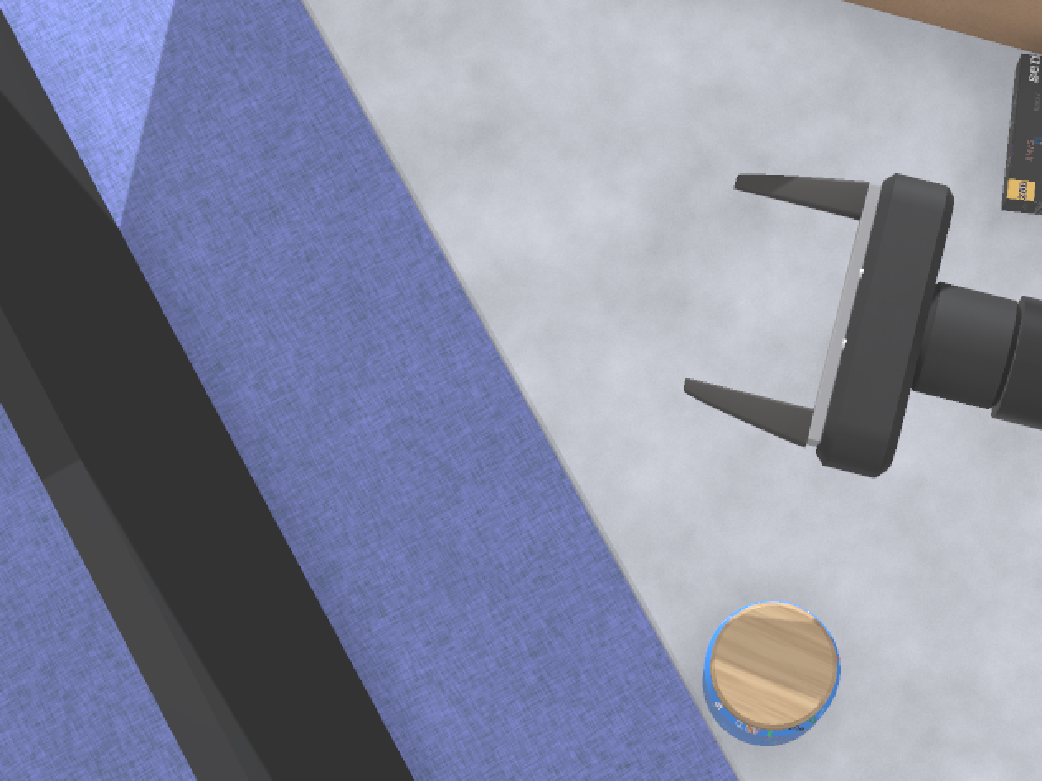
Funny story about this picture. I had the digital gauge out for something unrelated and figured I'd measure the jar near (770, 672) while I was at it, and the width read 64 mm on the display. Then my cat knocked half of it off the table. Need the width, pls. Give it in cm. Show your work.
Physical size: about 6.4 cm (your figure)
No estimate is needed, so the answer is 6.4 cm.
